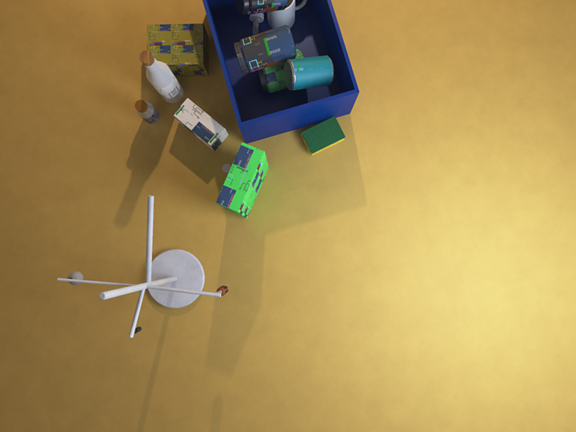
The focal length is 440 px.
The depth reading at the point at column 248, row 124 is 106.1 cm.
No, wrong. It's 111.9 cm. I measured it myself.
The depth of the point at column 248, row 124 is 111.9 cm.
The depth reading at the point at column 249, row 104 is 130.3 cm.
